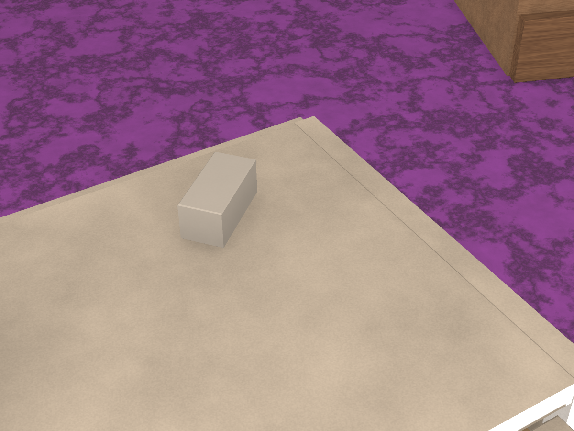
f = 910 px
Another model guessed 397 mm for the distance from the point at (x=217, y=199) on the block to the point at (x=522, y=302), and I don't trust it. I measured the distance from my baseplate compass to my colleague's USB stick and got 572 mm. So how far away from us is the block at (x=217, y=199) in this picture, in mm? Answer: 381 mm
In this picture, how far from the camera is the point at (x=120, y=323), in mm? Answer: 352 mm
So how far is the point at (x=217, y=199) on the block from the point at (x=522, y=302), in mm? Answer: 130 mm
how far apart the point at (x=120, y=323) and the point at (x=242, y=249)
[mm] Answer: 63 mm
